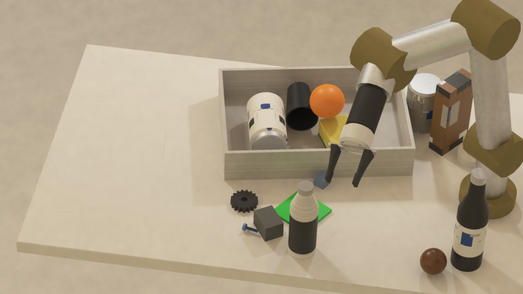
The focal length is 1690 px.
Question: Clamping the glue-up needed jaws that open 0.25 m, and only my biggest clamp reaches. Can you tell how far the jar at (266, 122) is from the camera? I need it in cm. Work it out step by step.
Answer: Real span ≈ 7.5 cm
Opposite edges: (248, 123), (284, 119)
Span in pixels = √((284 - 248)² + (123 - 119)²) = 36 px
Depth = focal length · real span / span in pixels = 1690 · 7.5 / 36 = 352.1 cm
